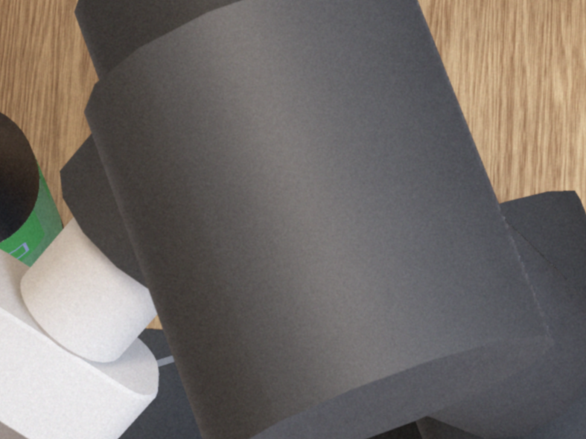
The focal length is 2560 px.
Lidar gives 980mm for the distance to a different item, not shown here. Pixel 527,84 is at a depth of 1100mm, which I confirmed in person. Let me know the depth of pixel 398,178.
588mm
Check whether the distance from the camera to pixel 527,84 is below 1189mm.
yes
